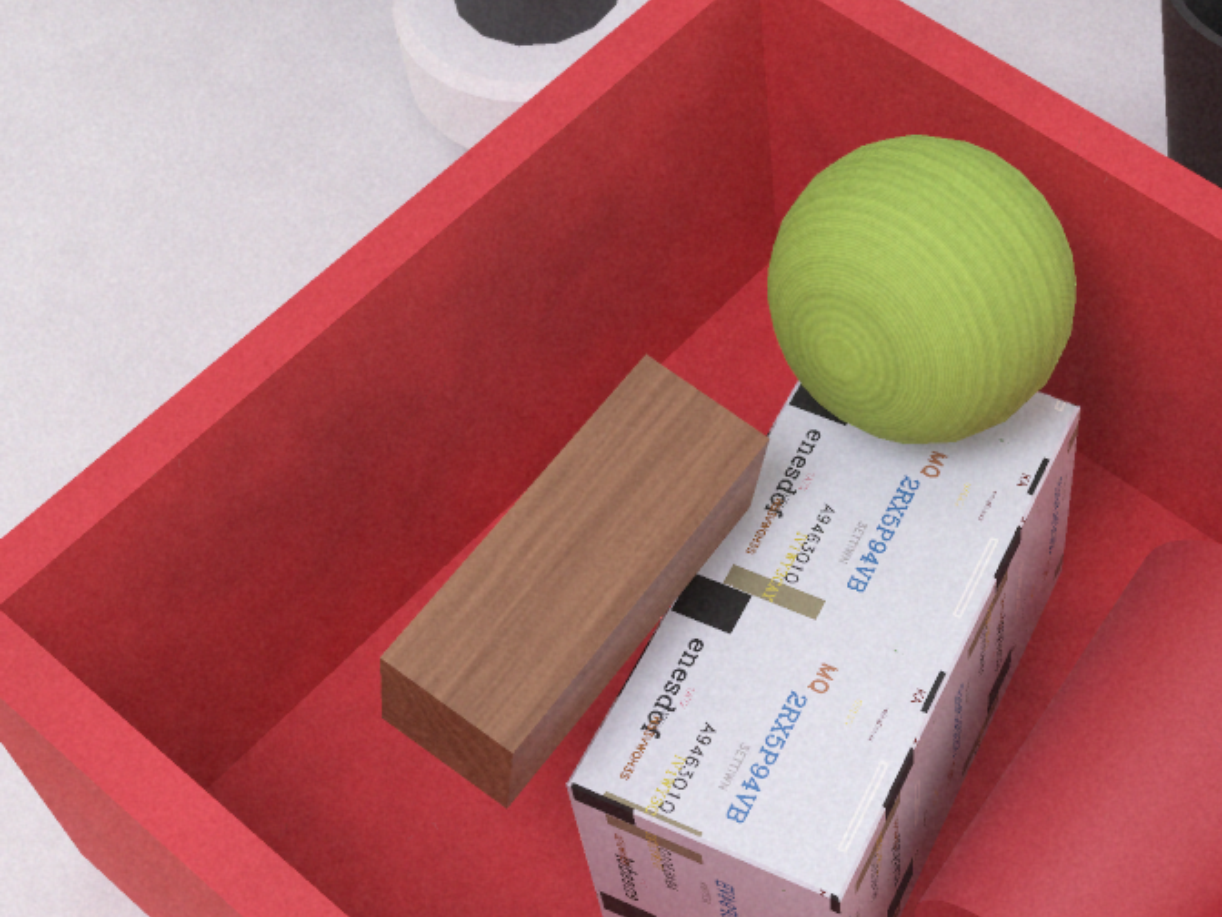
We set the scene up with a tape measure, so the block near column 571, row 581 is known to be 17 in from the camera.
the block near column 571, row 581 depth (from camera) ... 17 in.
